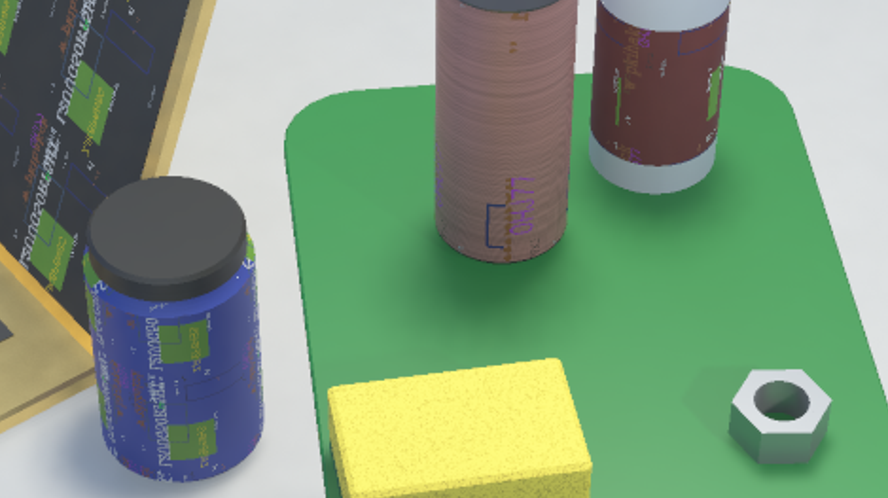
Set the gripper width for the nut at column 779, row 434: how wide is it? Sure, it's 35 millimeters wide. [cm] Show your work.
Actual size ≈ 3.5 cm (as stated)
There's nothing to calculate: the width is 3.5 cm.
